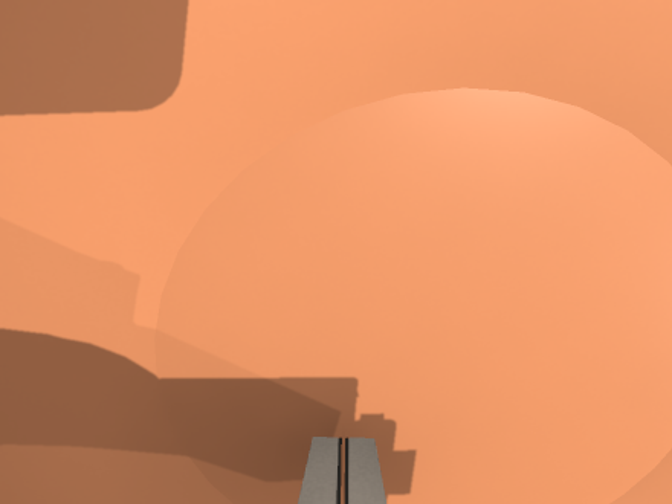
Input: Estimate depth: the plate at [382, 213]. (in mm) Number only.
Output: 102
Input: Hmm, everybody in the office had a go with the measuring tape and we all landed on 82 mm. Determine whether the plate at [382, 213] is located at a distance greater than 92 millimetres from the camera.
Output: no
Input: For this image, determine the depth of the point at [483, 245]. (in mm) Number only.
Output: 85
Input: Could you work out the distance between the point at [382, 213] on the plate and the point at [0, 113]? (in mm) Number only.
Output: 49
